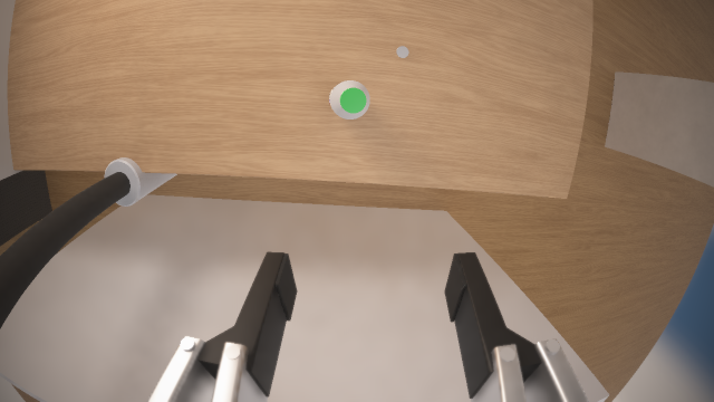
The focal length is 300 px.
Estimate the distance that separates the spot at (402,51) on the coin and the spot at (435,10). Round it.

10cm.

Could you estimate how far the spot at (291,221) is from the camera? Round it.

102cm.

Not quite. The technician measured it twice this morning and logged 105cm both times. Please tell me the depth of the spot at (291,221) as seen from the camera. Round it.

105cm.

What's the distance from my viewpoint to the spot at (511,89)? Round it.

49cm.

